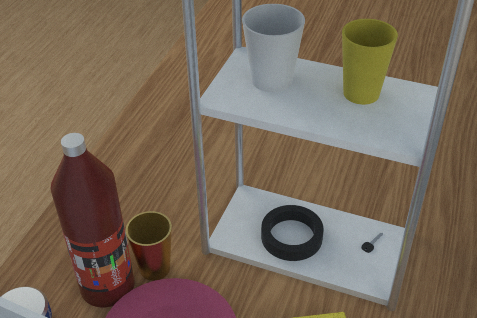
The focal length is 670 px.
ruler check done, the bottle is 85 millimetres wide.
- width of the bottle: 85 millimetres
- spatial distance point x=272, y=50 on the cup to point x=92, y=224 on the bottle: 343 millimetres
